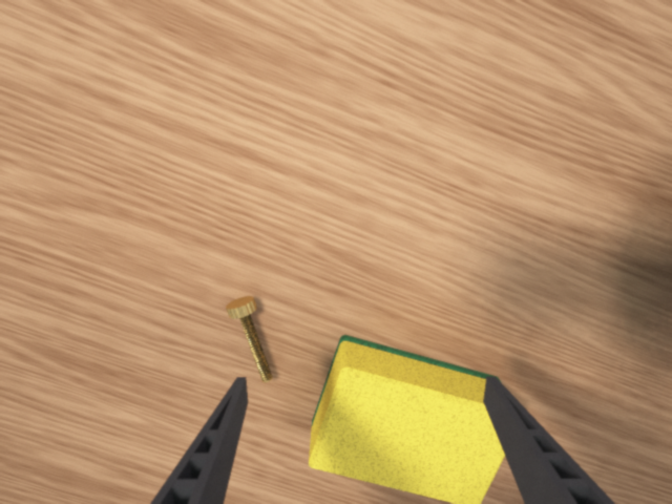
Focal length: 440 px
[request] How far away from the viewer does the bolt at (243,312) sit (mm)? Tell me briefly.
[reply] Seen from the camera, the bolt at (243,312) lies at a depth of 211 mm.
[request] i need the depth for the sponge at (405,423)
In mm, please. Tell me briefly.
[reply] The z-distance from the camera to the sponge at (405,423) is 205 mm.
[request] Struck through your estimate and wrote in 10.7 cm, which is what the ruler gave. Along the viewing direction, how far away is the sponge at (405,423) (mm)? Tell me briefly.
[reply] The z-distance from the camera to the sponge at (405,423) is 107 mm.
